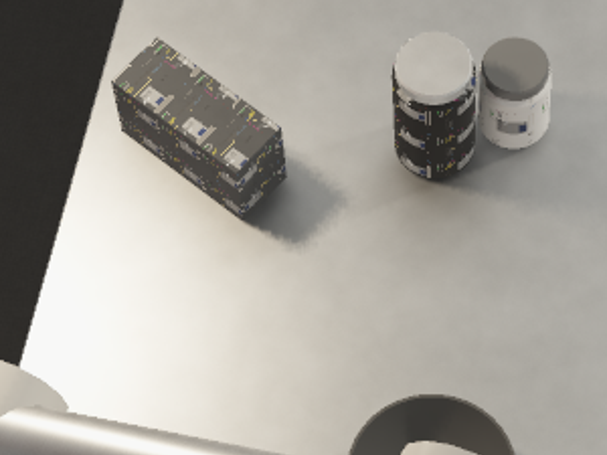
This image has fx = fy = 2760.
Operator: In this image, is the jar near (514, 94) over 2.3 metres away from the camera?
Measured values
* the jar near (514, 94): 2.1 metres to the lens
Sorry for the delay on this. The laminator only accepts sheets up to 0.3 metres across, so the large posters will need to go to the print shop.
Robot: no
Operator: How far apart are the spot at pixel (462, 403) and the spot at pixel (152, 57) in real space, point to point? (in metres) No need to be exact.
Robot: 0.4 metres
